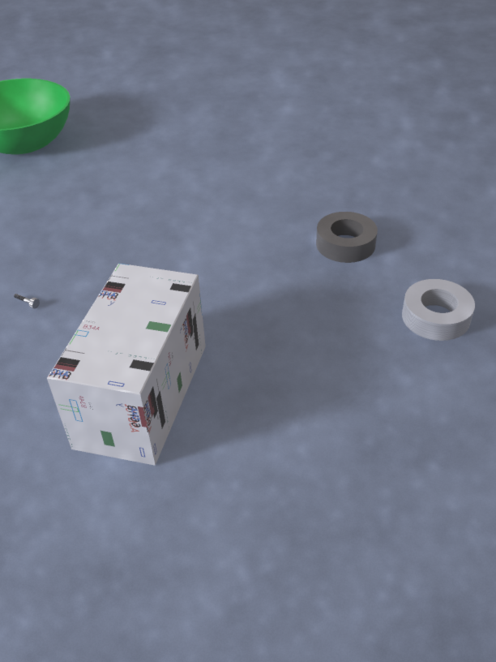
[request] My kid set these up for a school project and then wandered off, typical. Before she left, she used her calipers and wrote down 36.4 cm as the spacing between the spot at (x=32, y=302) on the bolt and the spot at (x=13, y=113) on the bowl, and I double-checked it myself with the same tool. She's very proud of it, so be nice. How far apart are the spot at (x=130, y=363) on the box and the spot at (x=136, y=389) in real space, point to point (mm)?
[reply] 24
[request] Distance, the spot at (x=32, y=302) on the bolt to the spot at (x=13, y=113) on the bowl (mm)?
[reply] 364
